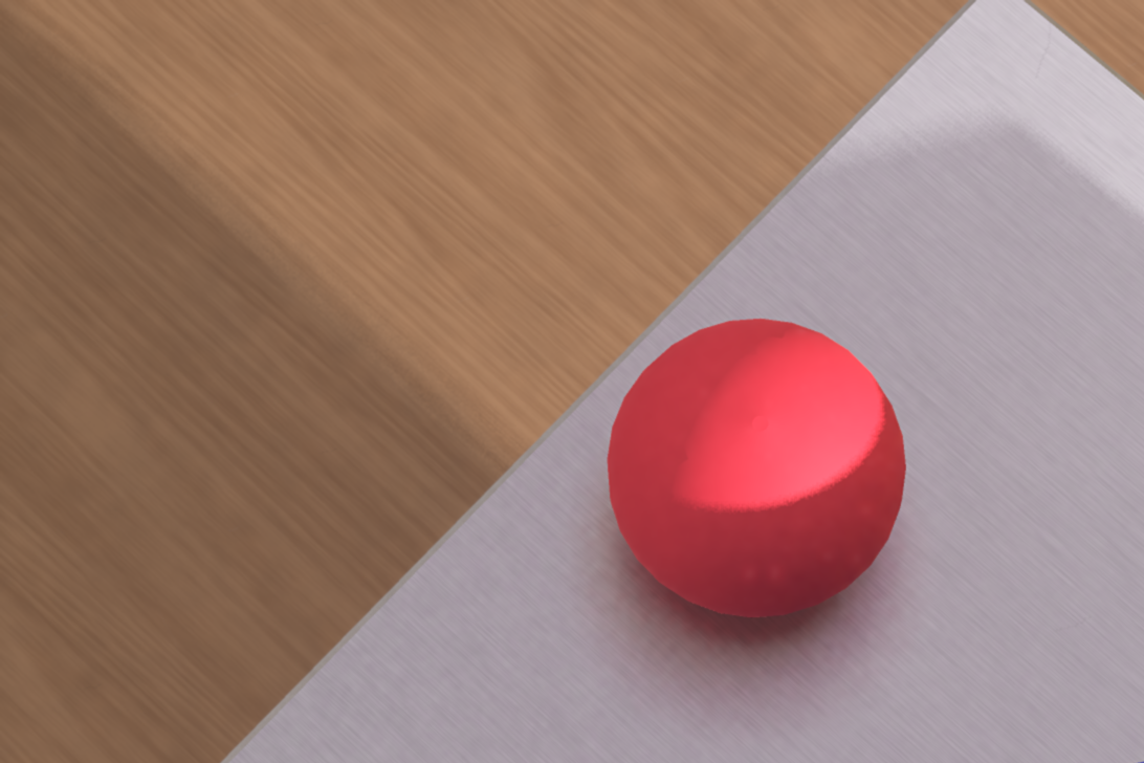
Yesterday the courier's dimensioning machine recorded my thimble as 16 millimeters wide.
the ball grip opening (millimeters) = 68
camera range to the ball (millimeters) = 793
